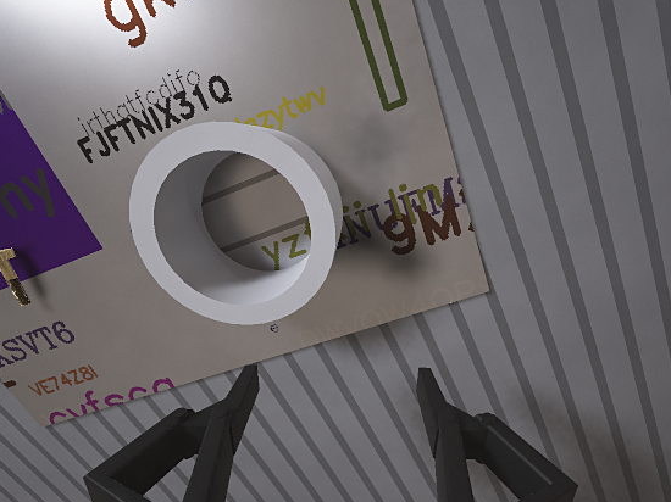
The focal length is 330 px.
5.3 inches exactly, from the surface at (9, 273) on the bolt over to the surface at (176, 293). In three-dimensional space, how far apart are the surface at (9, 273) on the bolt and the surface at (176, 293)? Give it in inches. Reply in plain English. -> You said it's 5.3 inches.
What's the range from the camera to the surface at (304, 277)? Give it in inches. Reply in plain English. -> Depth: 6.1 inches.
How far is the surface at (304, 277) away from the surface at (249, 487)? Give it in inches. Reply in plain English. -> It comes to 8.9 inches.
